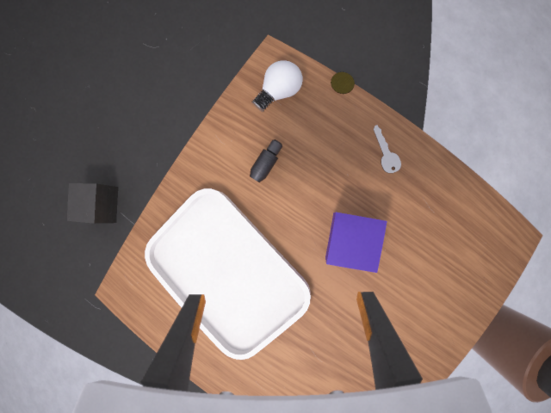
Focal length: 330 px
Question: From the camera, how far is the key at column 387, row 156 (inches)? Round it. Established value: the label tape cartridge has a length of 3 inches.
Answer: ~12 inches

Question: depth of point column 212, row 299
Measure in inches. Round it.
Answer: ~13 inches

